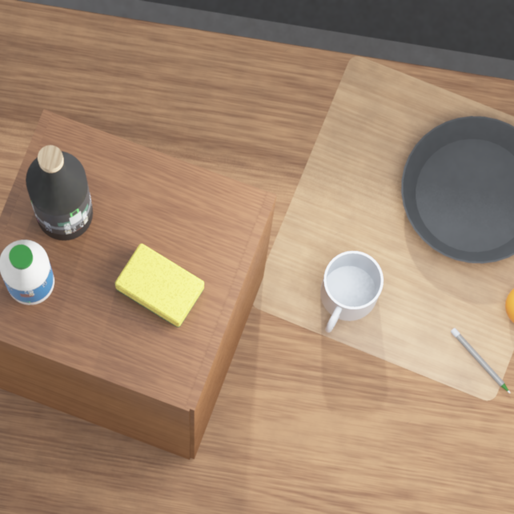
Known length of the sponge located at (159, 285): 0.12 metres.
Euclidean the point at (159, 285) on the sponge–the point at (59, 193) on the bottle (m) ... 0.27
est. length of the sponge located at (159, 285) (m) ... 0.12
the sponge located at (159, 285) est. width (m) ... 0.08
